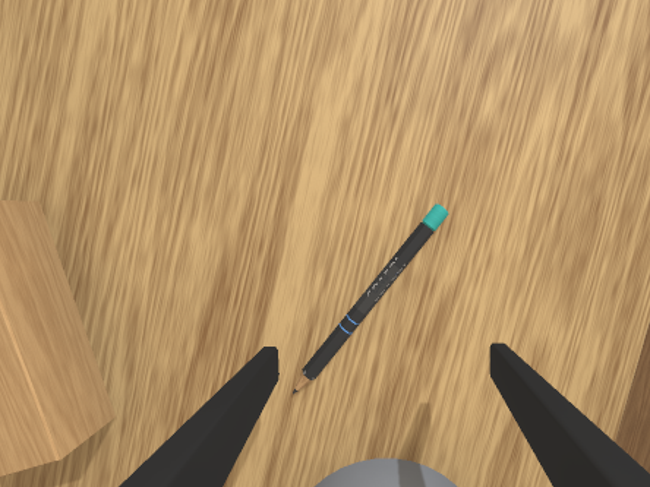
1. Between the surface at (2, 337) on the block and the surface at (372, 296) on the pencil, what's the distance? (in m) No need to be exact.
0.17 m
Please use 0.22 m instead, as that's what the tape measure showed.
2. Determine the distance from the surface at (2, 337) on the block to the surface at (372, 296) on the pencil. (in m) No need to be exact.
0.22 m
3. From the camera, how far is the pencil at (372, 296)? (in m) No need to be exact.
0.24 m
